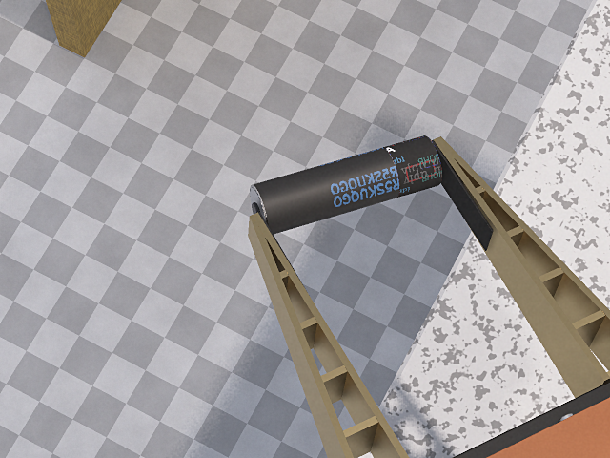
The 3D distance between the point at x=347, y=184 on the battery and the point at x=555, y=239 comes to 17 cm.
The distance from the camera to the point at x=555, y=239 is 67.9 cm.
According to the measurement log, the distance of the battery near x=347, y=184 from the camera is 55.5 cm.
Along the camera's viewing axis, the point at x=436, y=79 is 171.7 cm out.
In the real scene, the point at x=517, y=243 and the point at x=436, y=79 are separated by 117.6 cm, point to point.
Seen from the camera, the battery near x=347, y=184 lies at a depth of 55.5 cm.
